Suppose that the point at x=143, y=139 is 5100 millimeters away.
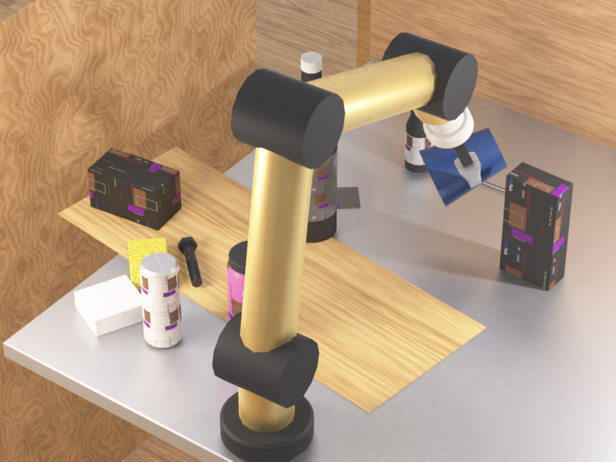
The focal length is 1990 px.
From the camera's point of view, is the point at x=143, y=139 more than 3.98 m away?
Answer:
yes
